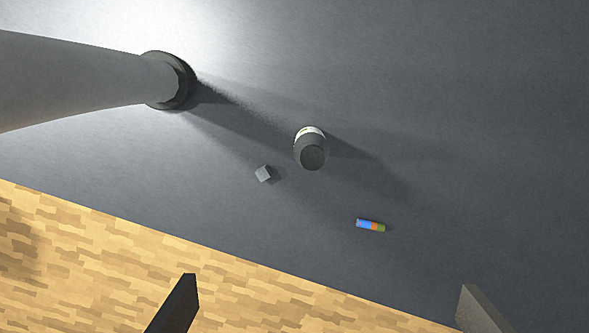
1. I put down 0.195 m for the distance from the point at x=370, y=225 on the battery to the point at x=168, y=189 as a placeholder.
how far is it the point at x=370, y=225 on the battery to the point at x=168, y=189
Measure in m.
0.369 m.
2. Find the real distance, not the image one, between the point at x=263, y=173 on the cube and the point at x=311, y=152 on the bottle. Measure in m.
0.152 m.
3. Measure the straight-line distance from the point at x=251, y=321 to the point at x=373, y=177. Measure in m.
1.331 m.
